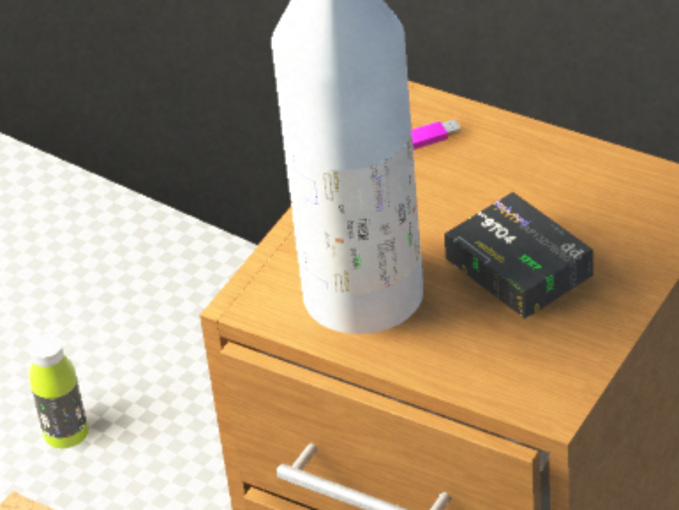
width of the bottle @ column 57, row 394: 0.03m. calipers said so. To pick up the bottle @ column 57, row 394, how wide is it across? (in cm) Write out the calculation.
Actual size ≈ 3.0 cm, as given
Answer: 3.0 cm
